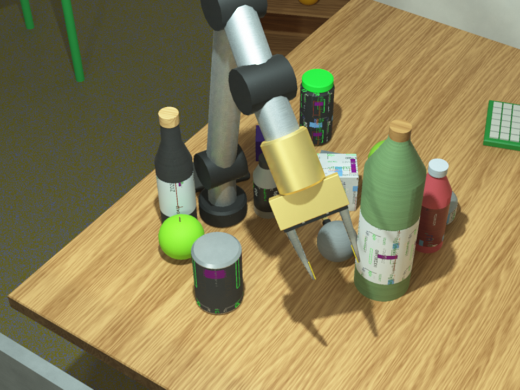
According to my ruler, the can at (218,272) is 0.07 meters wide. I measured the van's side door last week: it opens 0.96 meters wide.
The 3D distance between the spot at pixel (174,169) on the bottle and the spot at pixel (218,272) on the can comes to 0.19 meters.
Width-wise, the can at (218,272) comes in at 0.07 meters.
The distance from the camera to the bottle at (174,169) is 1.34 meters.
